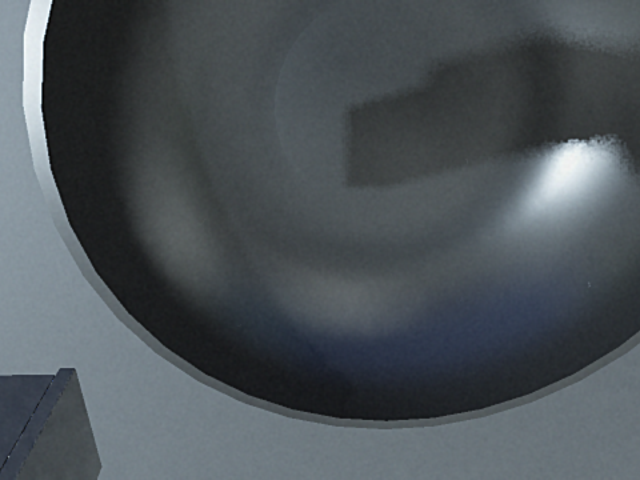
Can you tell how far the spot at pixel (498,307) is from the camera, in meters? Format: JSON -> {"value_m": 0.151}
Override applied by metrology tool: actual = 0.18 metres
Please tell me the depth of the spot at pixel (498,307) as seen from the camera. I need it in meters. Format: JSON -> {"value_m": 0.18}
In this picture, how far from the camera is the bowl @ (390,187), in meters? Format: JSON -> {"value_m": 0.177}
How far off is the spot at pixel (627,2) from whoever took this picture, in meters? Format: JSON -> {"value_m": 0.139}
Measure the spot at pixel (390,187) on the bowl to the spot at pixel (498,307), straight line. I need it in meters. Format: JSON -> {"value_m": 0.051}
